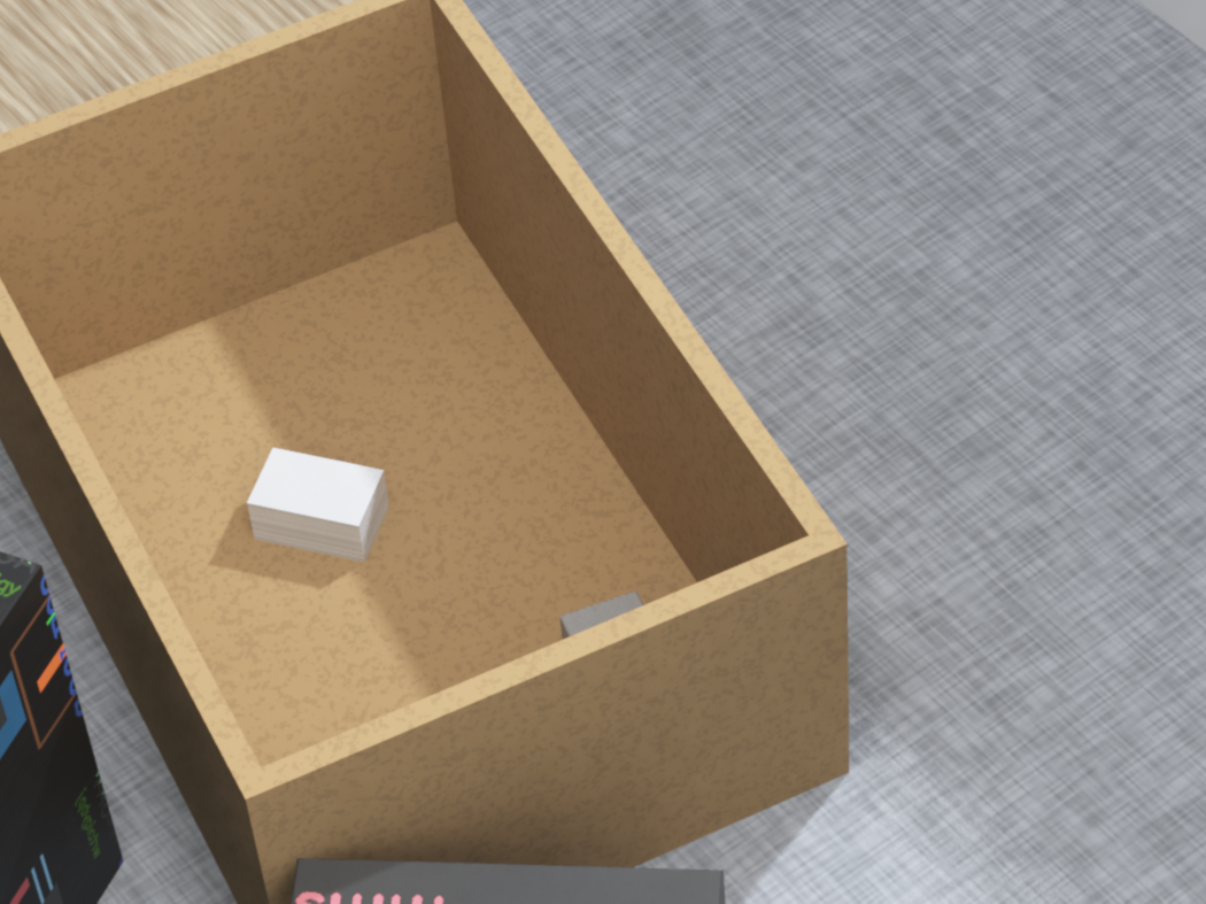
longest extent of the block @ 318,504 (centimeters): 5
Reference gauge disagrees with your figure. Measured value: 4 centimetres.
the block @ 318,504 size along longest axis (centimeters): 4
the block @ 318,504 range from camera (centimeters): 110
